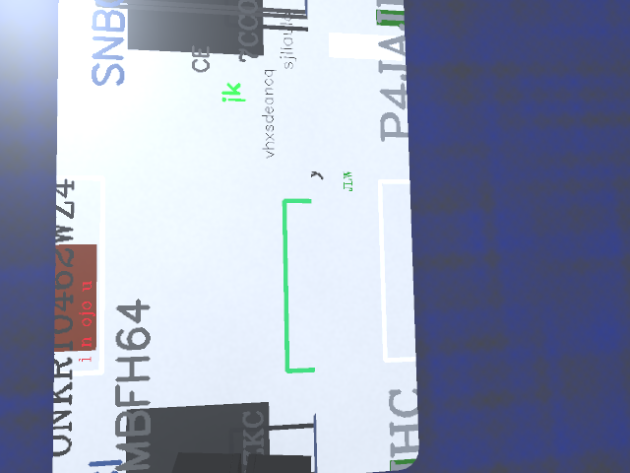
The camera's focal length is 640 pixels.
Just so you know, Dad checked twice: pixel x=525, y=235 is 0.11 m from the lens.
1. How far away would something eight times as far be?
0.88 m
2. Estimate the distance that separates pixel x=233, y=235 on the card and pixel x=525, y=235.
0.05 m
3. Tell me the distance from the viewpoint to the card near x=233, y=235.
0.1 m
